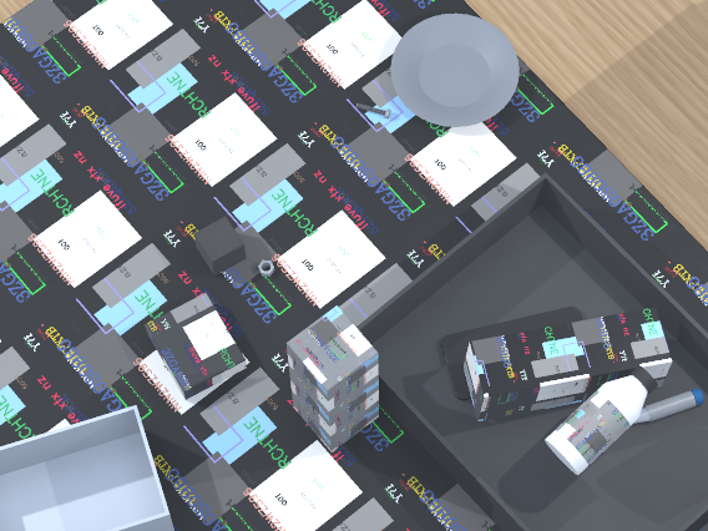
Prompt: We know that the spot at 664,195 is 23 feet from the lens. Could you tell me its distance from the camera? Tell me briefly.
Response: The depth of the spot at 664,195 is 23 feet.

